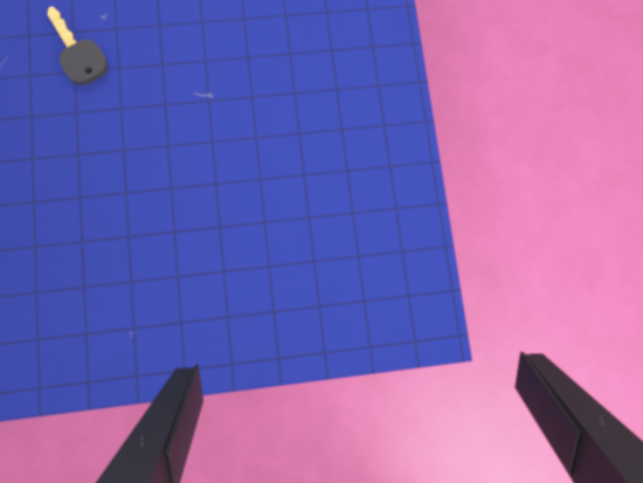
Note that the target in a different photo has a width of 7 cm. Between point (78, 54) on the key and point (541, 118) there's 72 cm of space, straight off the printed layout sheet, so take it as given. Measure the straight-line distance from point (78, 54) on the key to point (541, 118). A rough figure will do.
72 cm

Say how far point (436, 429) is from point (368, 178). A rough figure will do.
approximately 57 cm

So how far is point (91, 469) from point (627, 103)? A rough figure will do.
approximately 96 cm

